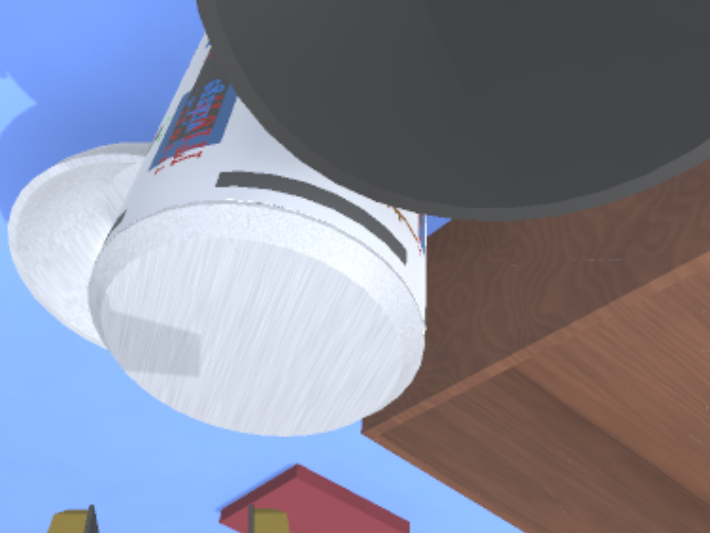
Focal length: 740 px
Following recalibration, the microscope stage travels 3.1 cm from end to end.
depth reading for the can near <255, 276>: 12.7 cm
